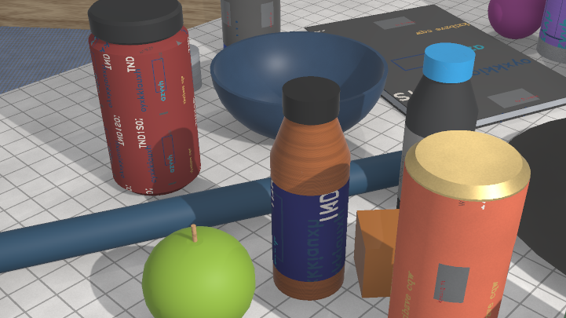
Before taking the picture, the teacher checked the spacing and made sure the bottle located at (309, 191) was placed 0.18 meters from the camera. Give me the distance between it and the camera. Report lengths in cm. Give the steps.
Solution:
Depth ~ 18.0 cm, as given
No estimate is needed, so the answer is 18.0 cm.
